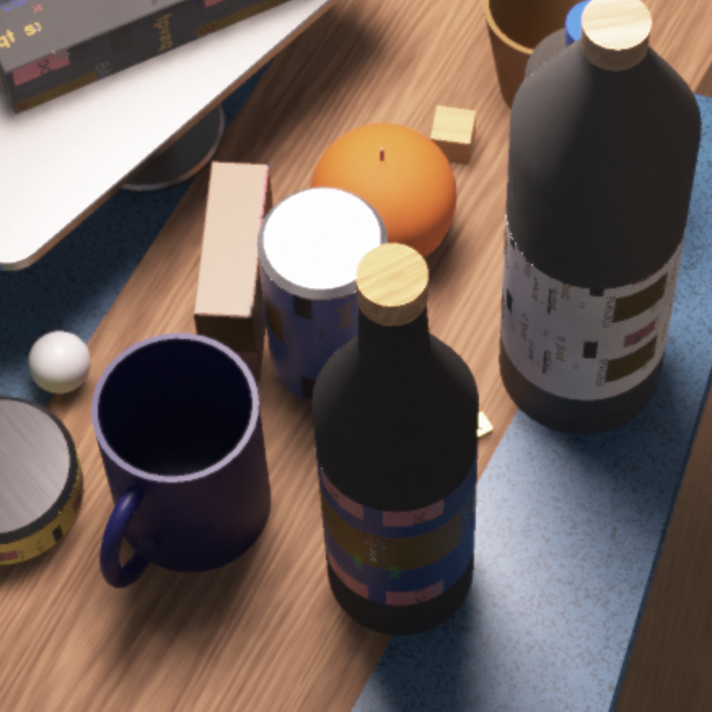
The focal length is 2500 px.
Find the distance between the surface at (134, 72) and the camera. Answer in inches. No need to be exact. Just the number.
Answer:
53
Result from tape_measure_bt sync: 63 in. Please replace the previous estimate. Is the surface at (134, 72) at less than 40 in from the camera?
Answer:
no
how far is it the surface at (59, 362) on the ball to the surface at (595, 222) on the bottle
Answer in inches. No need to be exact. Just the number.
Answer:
16
